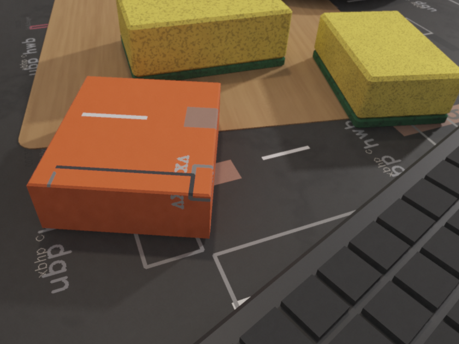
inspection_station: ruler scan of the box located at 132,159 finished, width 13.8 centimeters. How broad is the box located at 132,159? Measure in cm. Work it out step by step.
Physical size ≈ 13.8 cm, as given
So the width is 13.8 cm.
